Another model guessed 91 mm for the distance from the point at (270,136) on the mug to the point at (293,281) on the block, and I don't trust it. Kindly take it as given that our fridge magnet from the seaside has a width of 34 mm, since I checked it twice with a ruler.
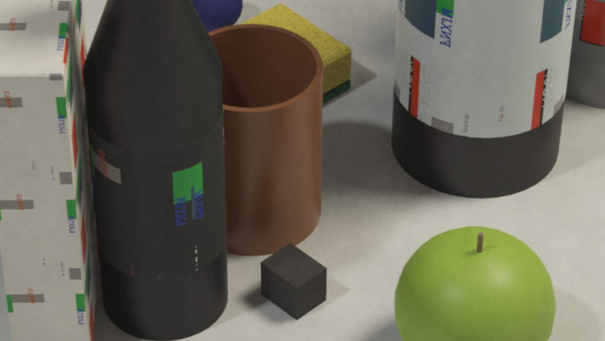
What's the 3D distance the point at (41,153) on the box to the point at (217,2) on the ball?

~278 mm

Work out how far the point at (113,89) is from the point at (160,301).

~119 mm

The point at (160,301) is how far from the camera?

~903 mm

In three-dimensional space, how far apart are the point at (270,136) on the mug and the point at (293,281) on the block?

~69 mm

